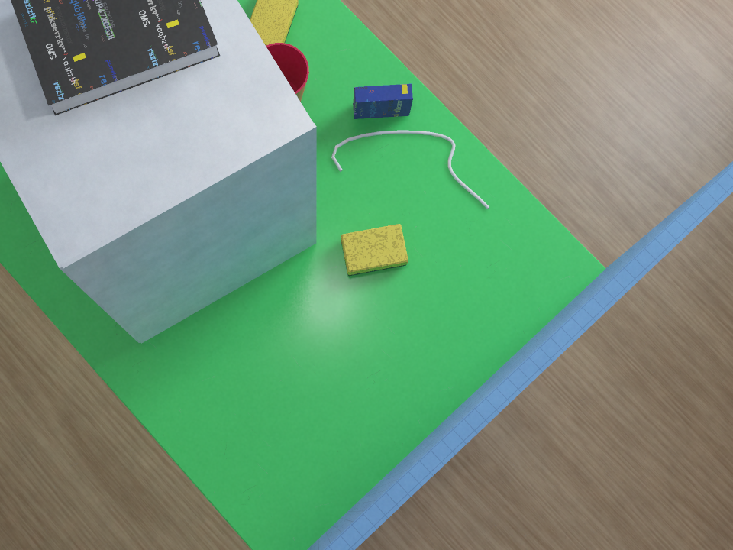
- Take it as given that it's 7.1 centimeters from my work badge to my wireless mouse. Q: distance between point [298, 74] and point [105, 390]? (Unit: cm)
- Around 107 centimeters.
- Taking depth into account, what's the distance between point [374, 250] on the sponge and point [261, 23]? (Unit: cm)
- Around 41 centimeters.
